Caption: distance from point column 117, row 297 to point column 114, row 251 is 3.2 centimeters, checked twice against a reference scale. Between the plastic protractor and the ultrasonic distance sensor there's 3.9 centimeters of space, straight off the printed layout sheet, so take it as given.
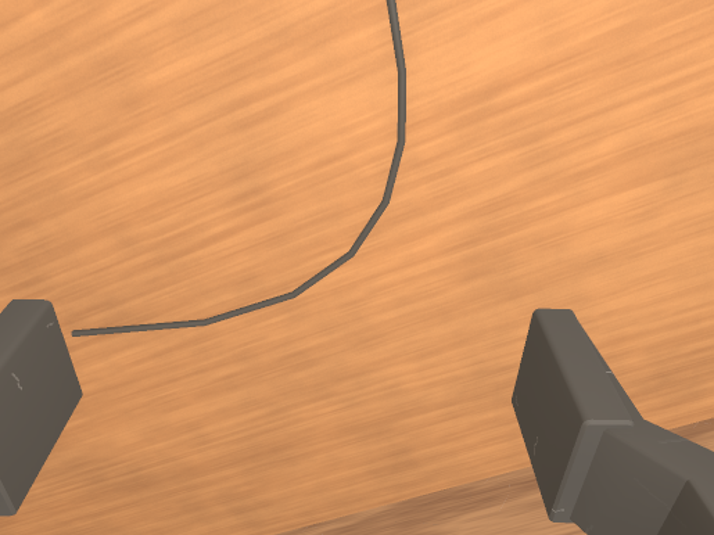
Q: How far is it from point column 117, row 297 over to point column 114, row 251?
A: 3.2 centimeters
